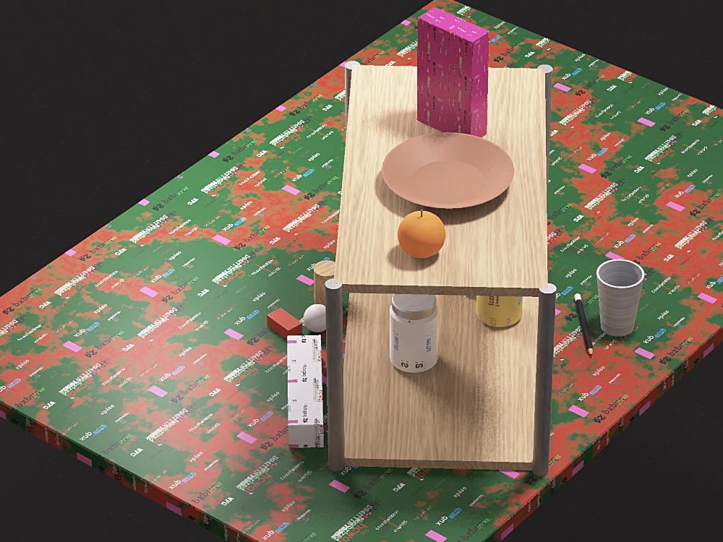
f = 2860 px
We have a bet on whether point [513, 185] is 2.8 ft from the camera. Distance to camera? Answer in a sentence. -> The distance from the camera to point [513, 185] is 12.5 ft.
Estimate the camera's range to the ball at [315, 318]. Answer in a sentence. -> In camera coordinates, the ball at [315, 318] has a depth of 13.2 ft.
